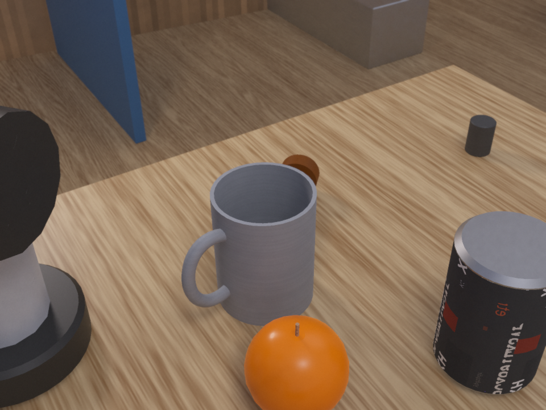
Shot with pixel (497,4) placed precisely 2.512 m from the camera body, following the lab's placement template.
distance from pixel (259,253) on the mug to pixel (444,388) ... 0.135 m
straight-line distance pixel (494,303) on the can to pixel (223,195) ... 0.178 m
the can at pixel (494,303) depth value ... 0.344 m
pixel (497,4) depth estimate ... 2.512 m
